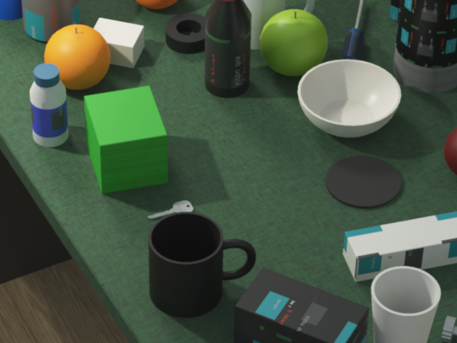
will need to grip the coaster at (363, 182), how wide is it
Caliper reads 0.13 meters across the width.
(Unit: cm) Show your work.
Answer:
Actual size = 13.0 cm (as stated)
So the width is 13.0 cm.
